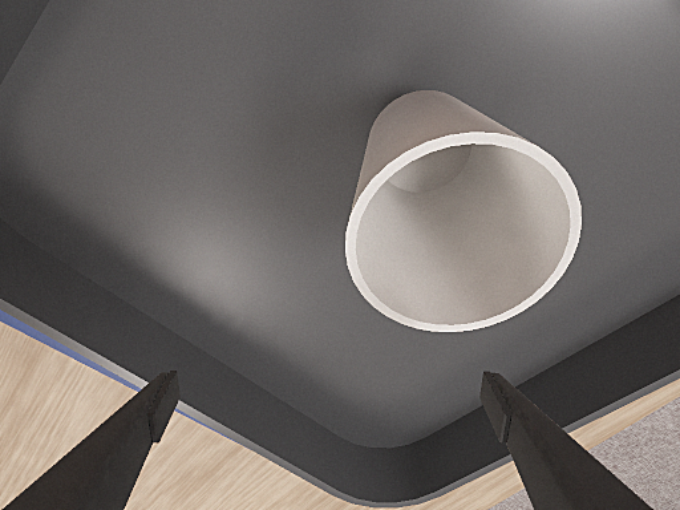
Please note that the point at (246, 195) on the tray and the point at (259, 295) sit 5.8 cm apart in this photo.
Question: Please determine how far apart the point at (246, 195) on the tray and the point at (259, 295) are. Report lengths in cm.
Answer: Straight line: 5.8 cm.

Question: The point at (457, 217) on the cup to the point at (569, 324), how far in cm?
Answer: It comes to 11.6 cm.

